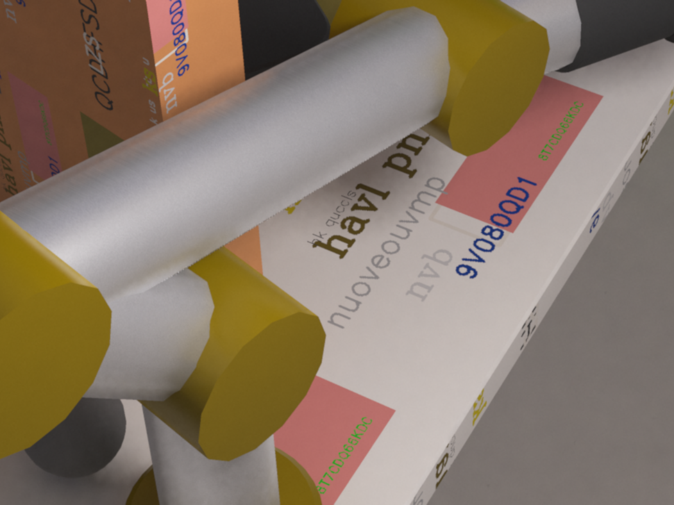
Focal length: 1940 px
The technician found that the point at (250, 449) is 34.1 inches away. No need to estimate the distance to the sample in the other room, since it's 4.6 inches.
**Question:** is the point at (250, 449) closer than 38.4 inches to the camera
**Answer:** yes

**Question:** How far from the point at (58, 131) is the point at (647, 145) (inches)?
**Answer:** ~15.3 inches

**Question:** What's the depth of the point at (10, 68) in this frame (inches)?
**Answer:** ~39.9 inches

